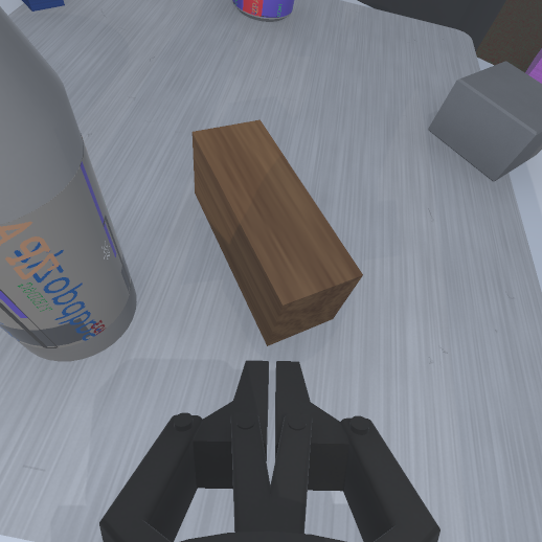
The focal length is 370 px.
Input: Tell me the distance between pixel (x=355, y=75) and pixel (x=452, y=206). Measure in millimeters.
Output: about 136 millimetres
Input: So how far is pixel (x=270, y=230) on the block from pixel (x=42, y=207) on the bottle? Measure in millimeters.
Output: about 77 millimetres
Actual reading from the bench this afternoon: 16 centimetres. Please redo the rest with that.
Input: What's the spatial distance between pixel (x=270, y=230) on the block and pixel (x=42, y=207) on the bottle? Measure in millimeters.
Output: 160 millimetres
